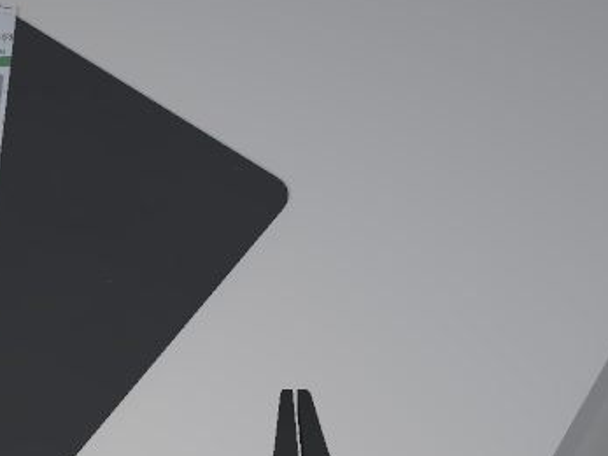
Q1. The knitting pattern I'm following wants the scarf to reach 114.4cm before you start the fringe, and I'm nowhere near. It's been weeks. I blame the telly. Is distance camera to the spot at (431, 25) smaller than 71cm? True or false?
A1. true

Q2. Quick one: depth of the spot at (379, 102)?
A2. That's 53.3cm.

